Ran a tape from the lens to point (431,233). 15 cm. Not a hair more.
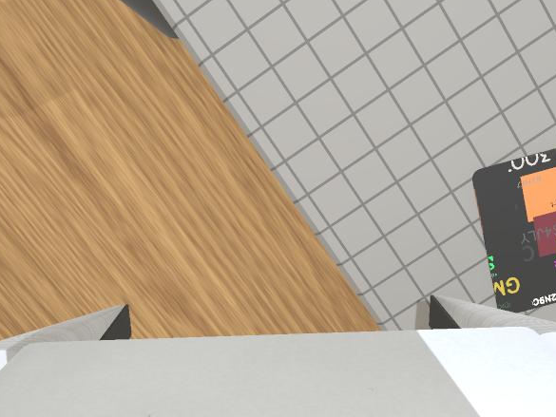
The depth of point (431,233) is 15 cm.
